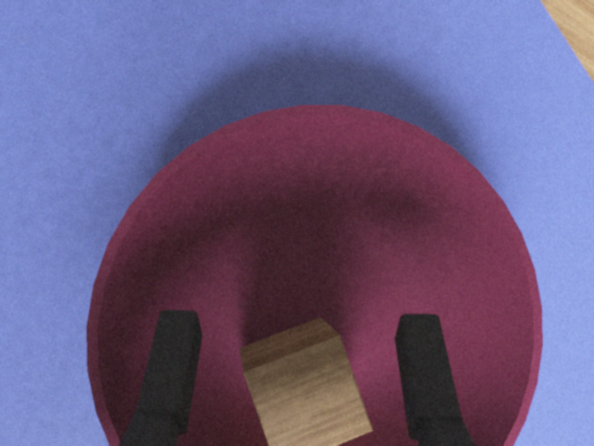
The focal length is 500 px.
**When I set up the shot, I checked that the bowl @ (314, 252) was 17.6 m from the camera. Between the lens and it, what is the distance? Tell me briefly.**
About 17.6 centimetres, going by the photo. Is 17.6 m a typo?

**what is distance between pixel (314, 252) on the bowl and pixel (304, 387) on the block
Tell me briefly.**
They're about 5 centimetres apart.

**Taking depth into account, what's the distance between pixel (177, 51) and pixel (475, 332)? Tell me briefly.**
About 14 centimetres, straight-line.

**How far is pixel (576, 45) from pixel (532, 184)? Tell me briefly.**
Roughly 5.9 centimetres.

